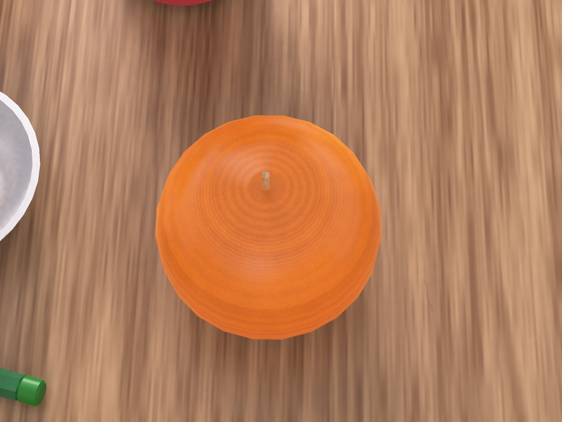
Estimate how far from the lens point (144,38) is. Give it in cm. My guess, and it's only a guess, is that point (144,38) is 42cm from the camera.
46.8cm

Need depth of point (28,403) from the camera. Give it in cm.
40.1cm

